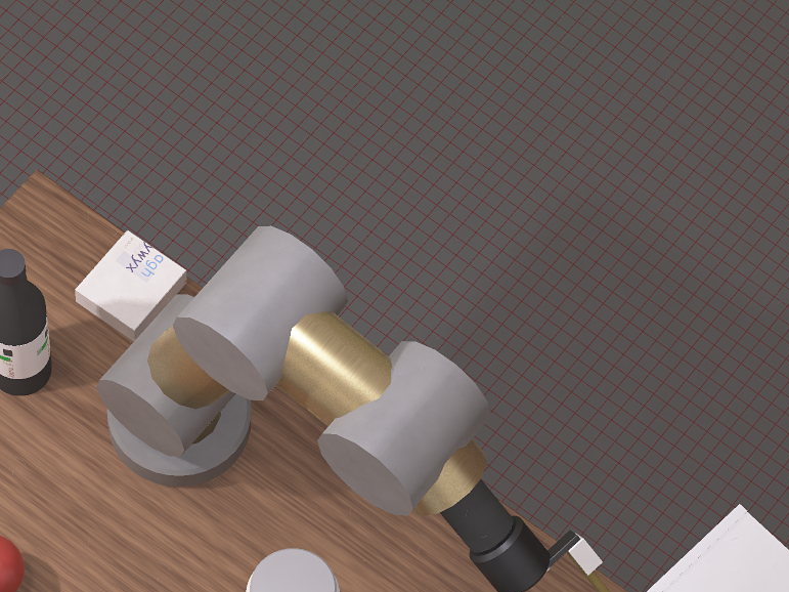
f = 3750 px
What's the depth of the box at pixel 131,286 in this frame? 369 cm
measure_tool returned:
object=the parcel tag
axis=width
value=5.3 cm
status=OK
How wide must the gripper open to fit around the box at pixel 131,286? 8 cm
